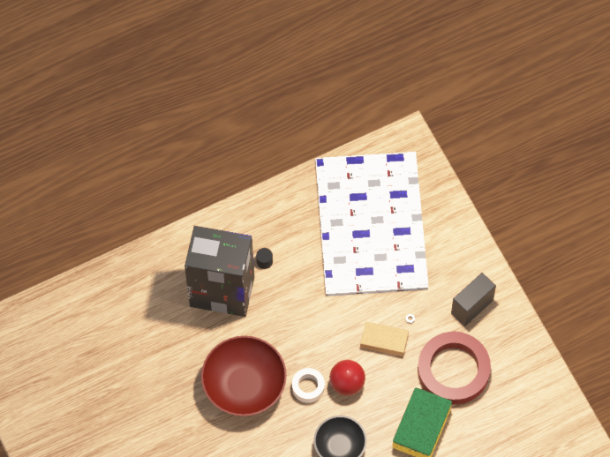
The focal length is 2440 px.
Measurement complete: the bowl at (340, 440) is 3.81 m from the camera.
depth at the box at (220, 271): 3.74 m
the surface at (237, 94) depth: 4.99 m
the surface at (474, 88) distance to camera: 4.99 m
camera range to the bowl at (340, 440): 3.81 m
